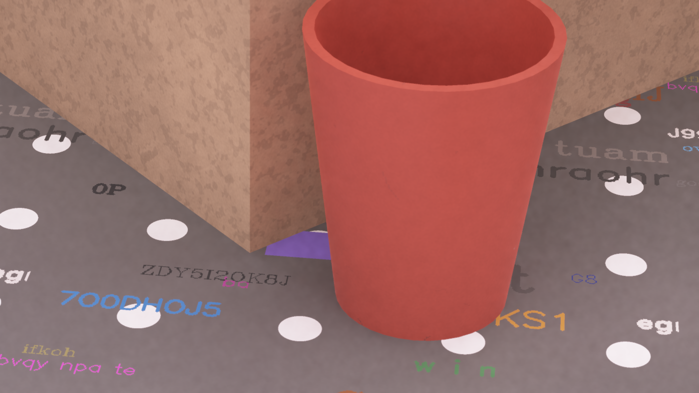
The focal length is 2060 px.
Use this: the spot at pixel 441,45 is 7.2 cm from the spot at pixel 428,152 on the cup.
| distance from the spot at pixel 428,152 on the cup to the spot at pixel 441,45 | 7.2 cm. |
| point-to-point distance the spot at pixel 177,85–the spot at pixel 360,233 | 10.1 cm. |
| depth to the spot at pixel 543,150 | 76.9 cm. |
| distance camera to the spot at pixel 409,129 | 61.1 cm. |
